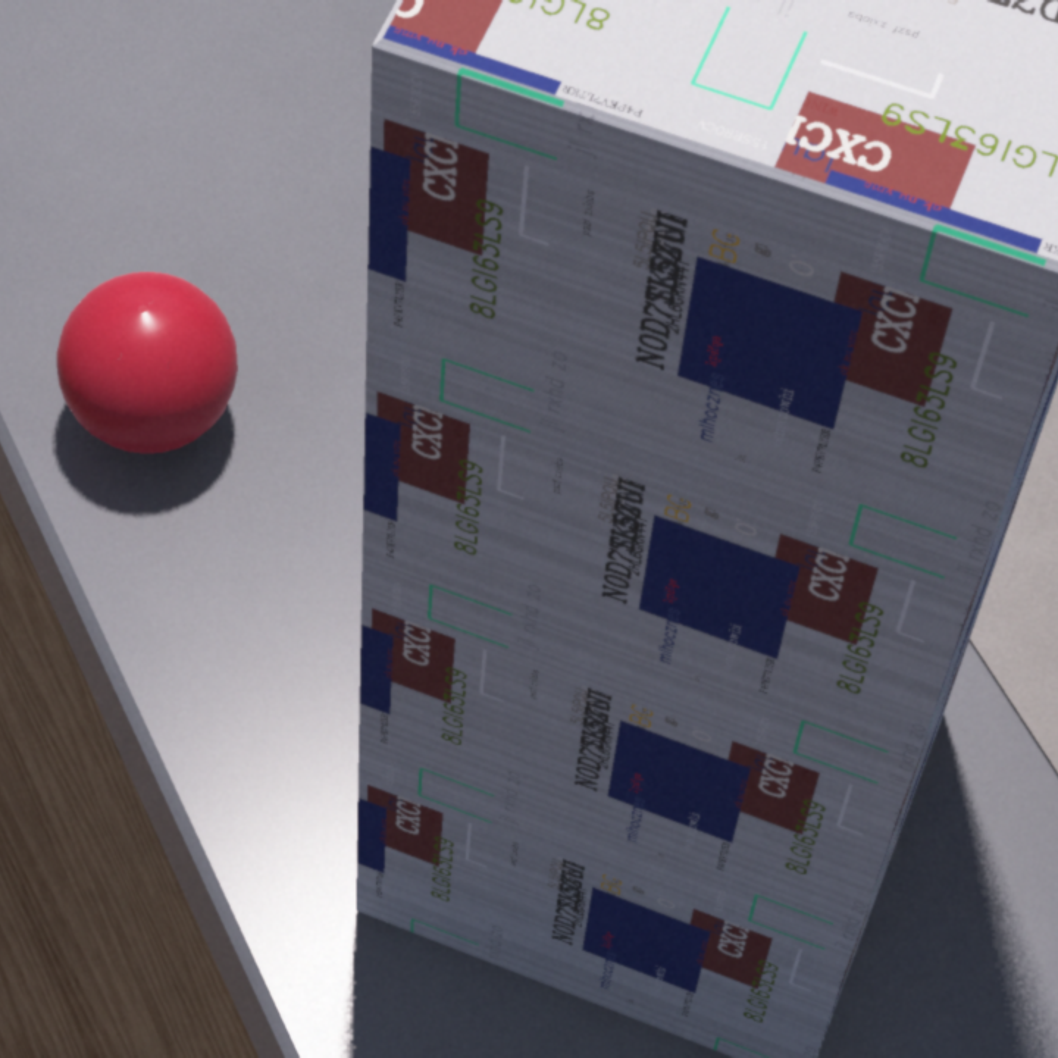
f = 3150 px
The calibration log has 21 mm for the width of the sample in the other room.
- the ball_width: 30 mm.
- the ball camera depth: 525 mm.
